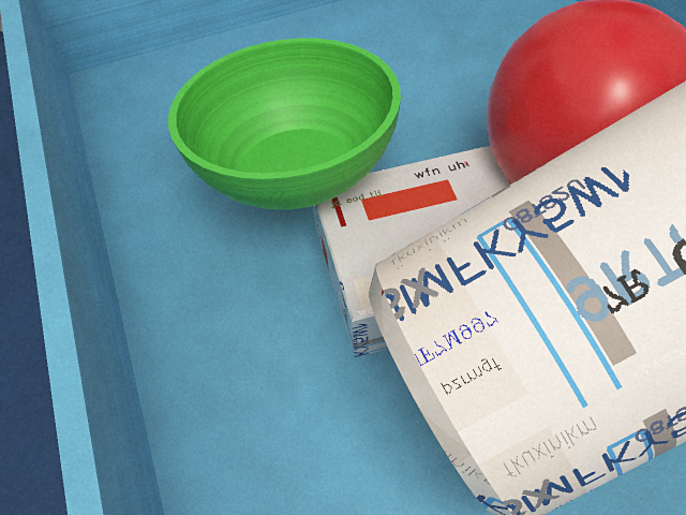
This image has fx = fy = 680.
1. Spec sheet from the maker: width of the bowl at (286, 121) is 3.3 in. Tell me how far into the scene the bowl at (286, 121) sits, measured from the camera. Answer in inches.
Approx. 11.7 in.
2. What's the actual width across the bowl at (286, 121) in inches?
3.3 in.
